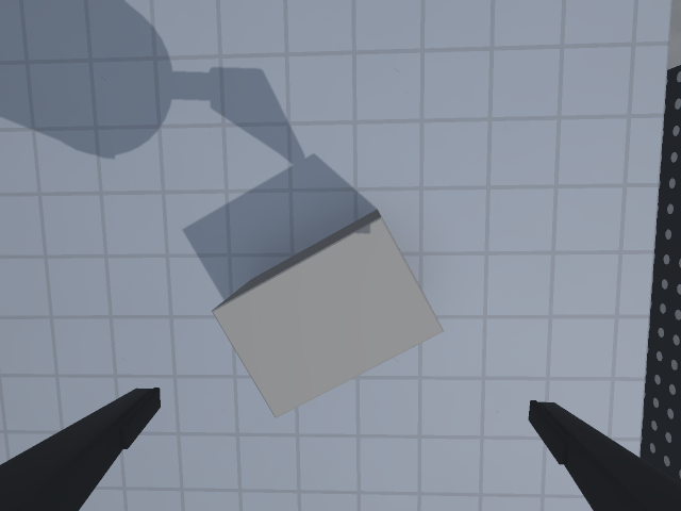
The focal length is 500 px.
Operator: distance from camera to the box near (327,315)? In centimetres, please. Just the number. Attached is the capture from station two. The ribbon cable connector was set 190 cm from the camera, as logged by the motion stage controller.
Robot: 25.3
